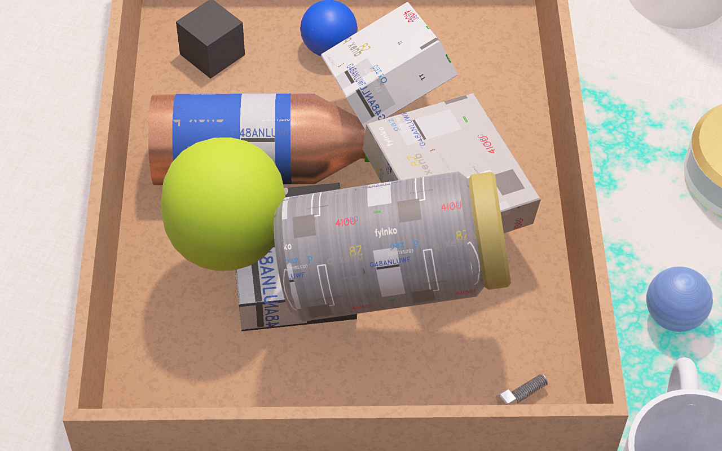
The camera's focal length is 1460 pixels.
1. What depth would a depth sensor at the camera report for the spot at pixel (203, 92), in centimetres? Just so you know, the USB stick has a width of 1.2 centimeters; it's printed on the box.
About 101 centimeters.
